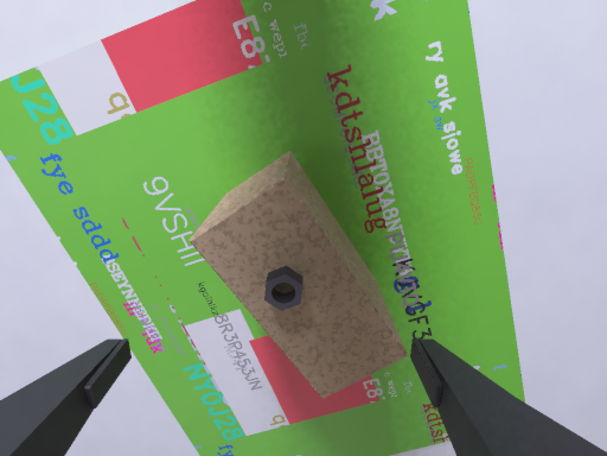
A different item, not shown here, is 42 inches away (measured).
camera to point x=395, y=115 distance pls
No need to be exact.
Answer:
around 8 inches
